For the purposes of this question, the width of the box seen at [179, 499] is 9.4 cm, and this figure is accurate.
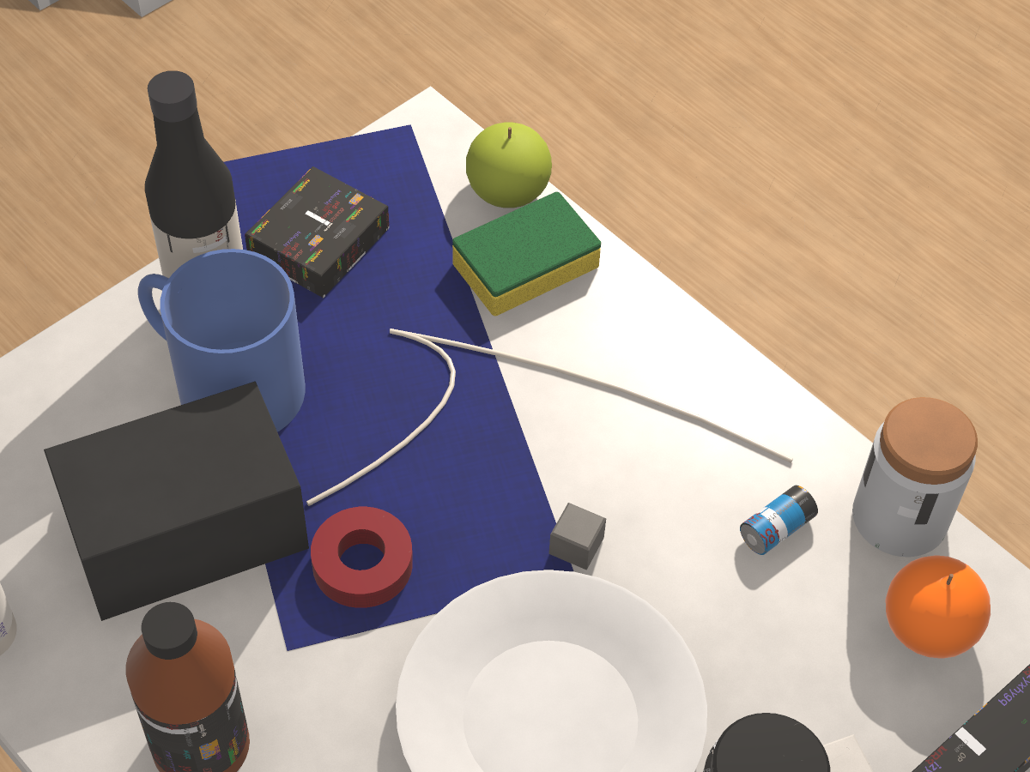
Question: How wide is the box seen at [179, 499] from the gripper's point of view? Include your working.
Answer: Real size = 9.4 cm, as given
Answer: 9.4 cm
